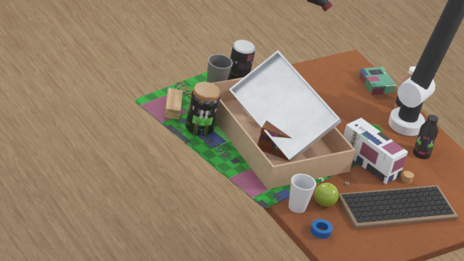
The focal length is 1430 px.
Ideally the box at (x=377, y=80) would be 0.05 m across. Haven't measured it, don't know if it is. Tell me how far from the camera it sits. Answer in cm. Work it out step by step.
True size ≈ 8.7 cm
Opposite edges: (362, 81), (392, 79)
Apparent size = √((392 − 362)² + (81 − 79)²) = 30 px
Depth = focal length × true size ÷ apparent size = 1430 × 8.7 ÷ 30 = 414.7 cm
